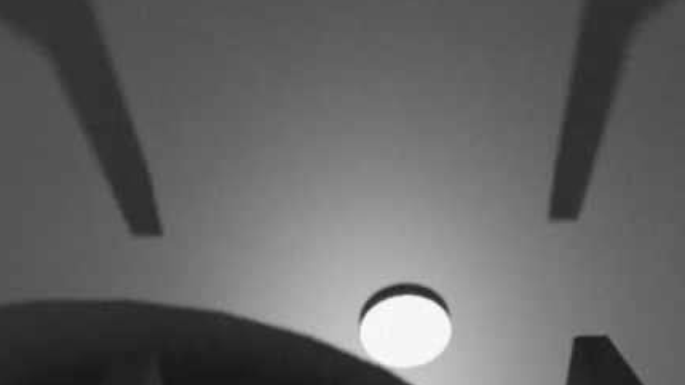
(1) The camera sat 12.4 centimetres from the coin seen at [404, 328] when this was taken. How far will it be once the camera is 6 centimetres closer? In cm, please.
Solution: 6.4 centimetres
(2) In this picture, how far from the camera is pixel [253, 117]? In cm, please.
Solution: 10.6 centimetres
